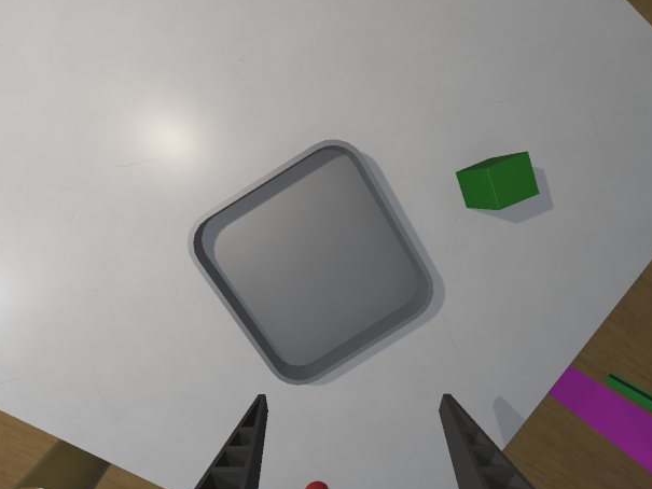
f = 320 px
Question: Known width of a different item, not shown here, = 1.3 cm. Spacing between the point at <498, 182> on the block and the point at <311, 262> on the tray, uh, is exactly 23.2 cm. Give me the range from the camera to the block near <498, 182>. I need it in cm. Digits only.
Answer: 35.4

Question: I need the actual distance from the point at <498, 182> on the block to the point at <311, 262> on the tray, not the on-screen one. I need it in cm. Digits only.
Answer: 23.2

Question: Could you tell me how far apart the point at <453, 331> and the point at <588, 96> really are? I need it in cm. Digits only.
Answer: 35.3

